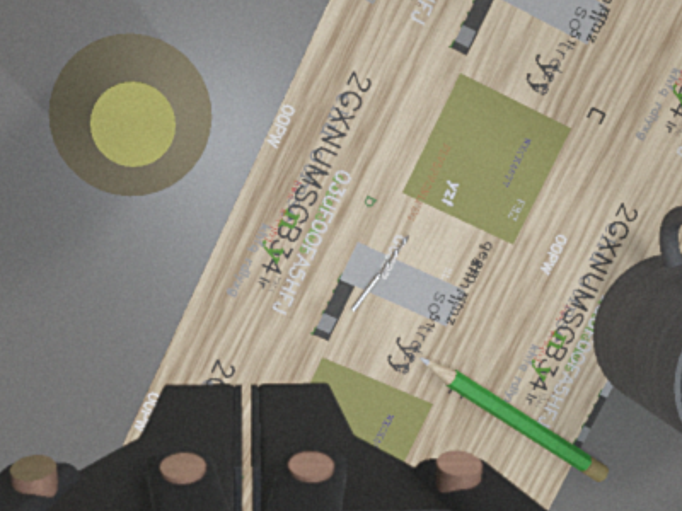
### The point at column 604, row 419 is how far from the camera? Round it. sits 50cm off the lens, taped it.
50cm

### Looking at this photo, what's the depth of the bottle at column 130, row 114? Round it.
30cm

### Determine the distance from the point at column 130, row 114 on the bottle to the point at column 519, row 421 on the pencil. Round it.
26cm

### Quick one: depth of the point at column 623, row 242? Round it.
48cm

